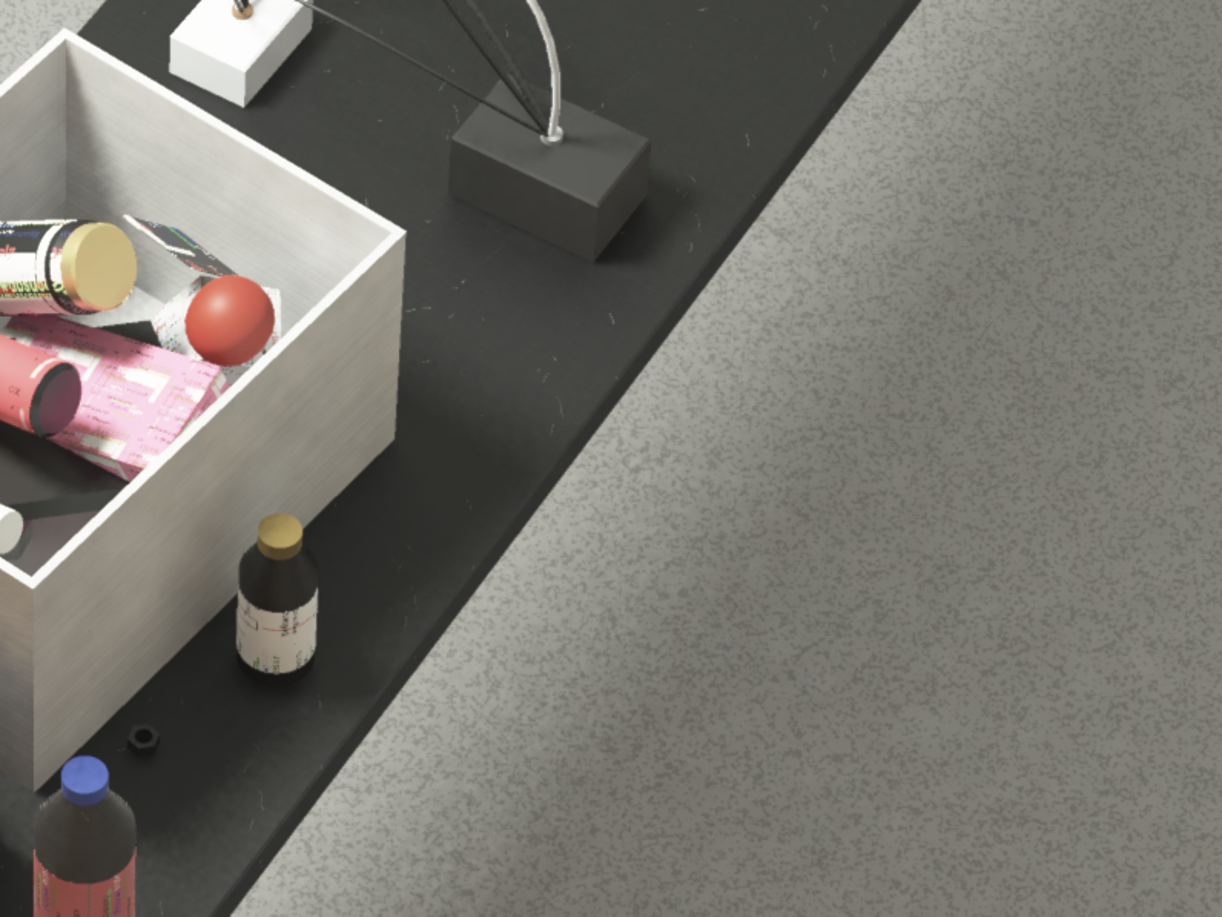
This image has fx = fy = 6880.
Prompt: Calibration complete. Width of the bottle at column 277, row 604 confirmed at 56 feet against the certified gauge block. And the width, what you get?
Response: That 56 feet doesn't fit this picture. I'd estimate 0.2 feet.

